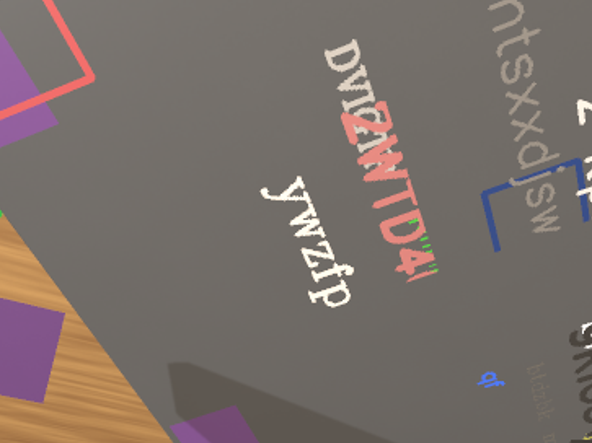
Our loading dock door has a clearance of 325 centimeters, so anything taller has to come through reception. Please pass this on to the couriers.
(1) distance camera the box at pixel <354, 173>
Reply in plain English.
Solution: The depth at the box at pixel <354, 173> is 13 centimeters.
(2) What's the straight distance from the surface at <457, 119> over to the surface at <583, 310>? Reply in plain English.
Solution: A string stretched from the surface at <457, 119> to the surface at <583, 310> would measure 6.6 centimeters.
